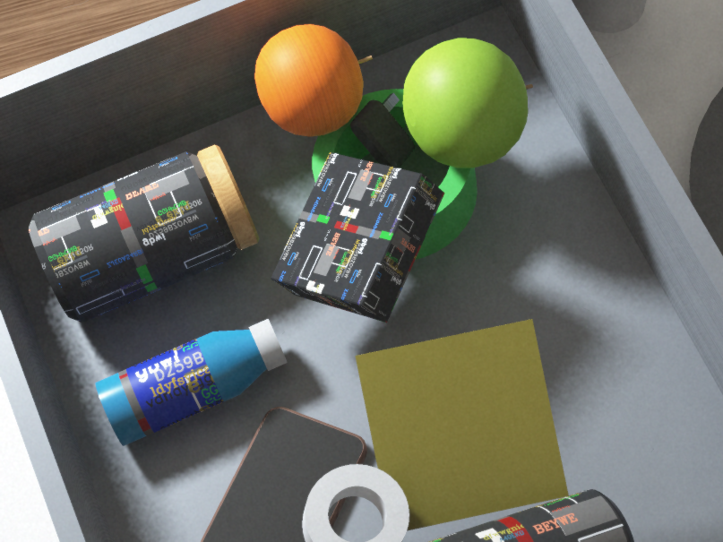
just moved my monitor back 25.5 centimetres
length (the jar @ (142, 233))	12.8 centimetres
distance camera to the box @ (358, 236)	106.7 centimetres
